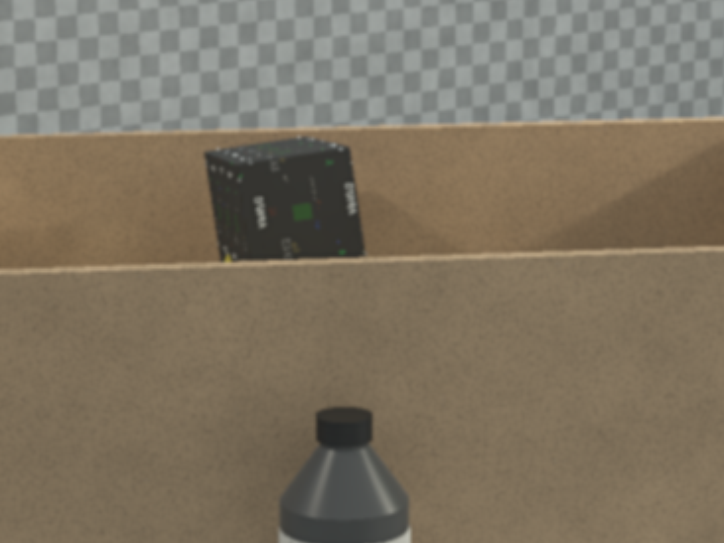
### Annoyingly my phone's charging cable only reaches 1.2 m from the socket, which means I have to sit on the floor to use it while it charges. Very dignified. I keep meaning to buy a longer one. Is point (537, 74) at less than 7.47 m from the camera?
Yes

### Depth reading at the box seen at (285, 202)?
1.53 m

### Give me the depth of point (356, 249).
1.54 m

